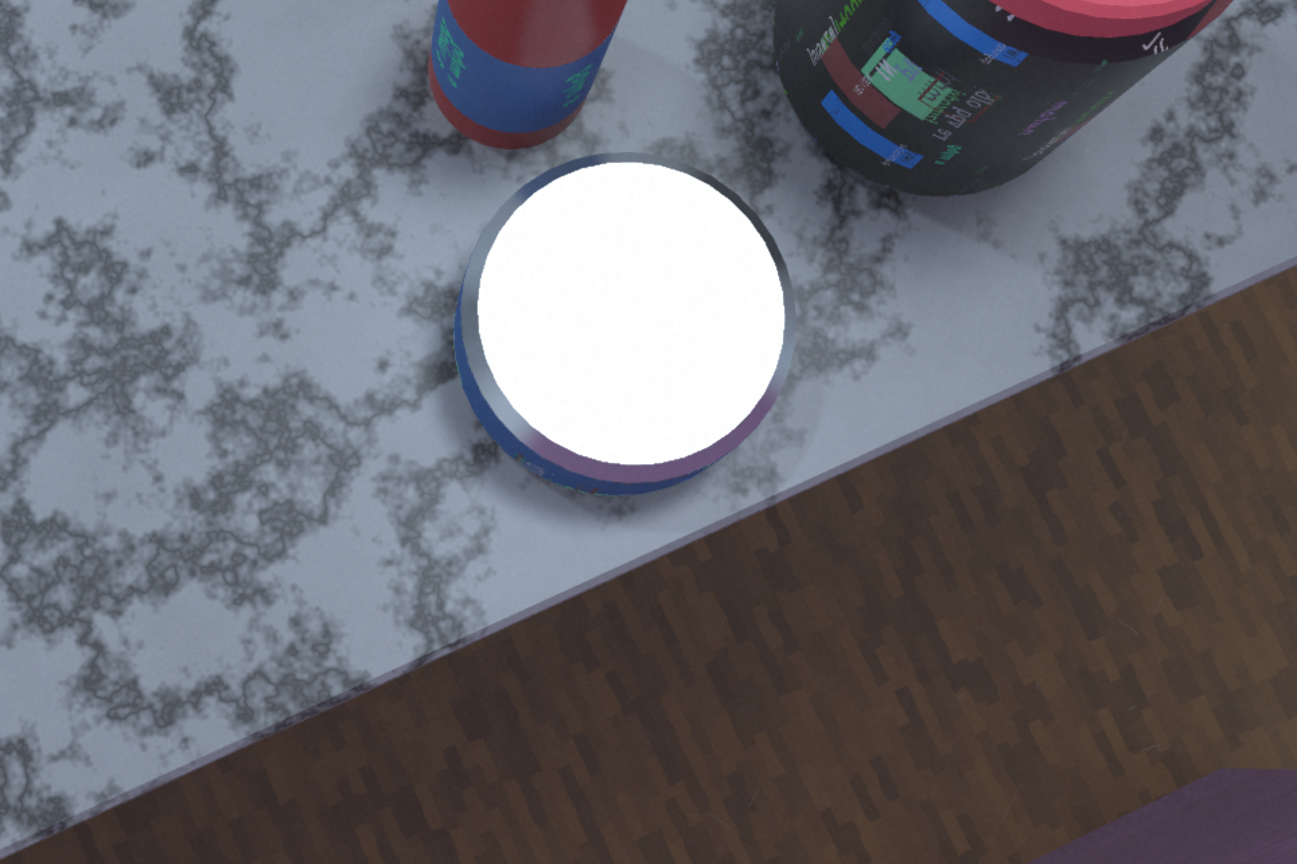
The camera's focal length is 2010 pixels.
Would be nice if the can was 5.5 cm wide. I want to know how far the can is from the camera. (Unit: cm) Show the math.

Physical span ≈ 8.7 cm
Opposite edges: (499, 446), (743, 202)
Span in pixels = √((743 - 499)² + (446 - 202)²) = 345 px
Depth = focal length · physical span / span in pixels = 2010 · 8.7 / 345 = 50.7 cm
